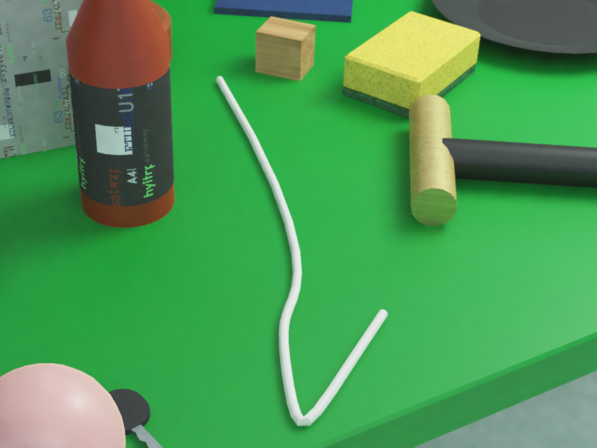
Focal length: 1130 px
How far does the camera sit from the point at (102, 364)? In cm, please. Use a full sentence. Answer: The distance from the camera to the point at (102, 364) is 55.7 centimetres.
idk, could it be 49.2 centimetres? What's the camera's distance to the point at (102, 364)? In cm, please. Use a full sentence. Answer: Seen from the camera, the point at (102, 364) lies at a depth of 55.7 centimetres.
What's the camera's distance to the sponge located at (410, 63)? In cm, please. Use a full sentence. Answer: Measured from the camera, the sponge located at (410, 63) is 76.1 centimetres away.
